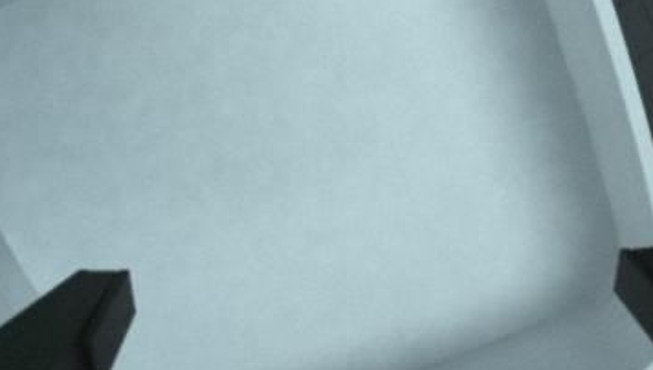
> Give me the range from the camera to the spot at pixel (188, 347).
29 centimetres
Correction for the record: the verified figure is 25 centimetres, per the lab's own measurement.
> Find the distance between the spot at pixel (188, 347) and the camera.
25 centimetres
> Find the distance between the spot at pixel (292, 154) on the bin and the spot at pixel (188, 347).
9 centimetres
